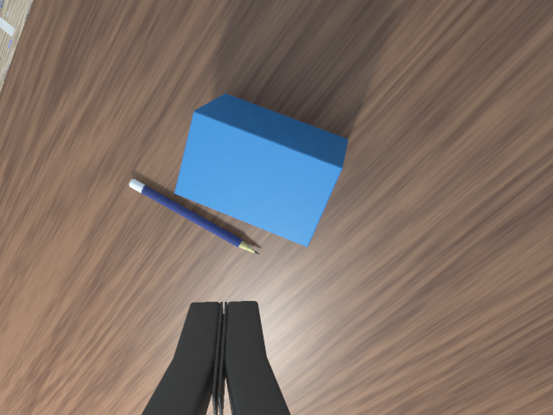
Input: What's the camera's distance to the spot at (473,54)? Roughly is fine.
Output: 29 centimetres
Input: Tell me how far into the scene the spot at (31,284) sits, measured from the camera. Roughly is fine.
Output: 46 centimetres
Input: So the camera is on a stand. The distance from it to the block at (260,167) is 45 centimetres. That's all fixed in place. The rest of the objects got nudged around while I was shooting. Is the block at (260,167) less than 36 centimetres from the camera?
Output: No
